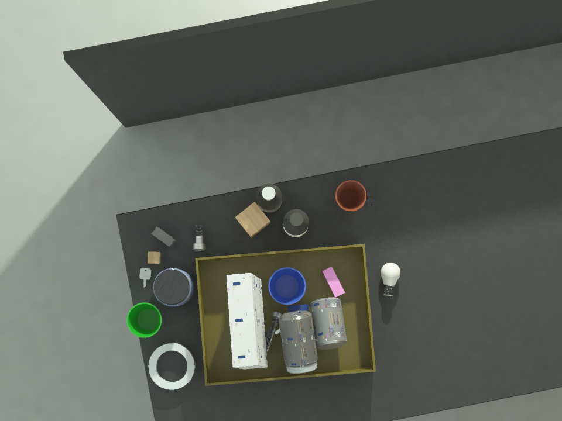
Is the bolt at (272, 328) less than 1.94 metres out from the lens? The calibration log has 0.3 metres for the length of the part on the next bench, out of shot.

no

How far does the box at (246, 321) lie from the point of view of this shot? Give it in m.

2.82

